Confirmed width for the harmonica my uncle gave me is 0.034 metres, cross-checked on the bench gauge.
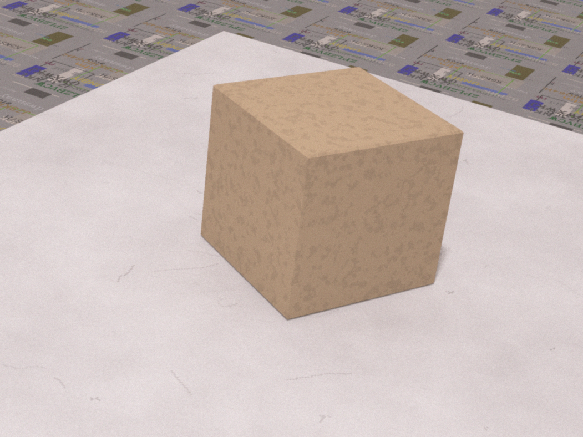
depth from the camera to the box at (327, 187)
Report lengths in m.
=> 0.375 metres
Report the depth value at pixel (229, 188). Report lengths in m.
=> 0.414 metres
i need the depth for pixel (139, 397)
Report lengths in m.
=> 0.347 metres
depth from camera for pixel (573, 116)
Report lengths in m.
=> 2.763 metres
